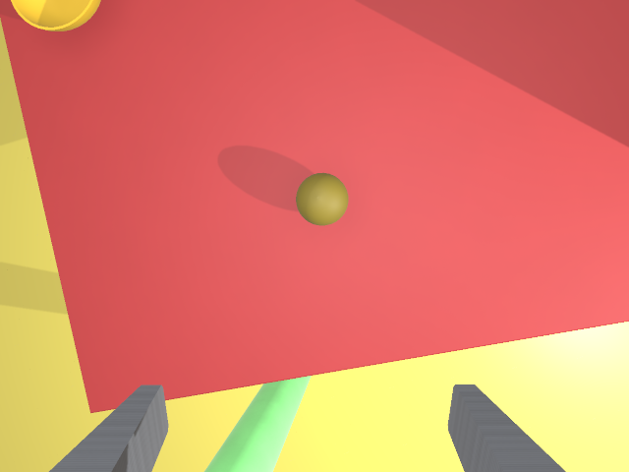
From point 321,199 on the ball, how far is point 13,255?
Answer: 1538 millimetres.
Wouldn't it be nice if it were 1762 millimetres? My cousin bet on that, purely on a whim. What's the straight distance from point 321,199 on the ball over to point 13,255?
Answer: 1538 millimetres.
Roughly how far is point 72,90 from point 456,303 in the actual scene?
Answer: 534 millimetres.
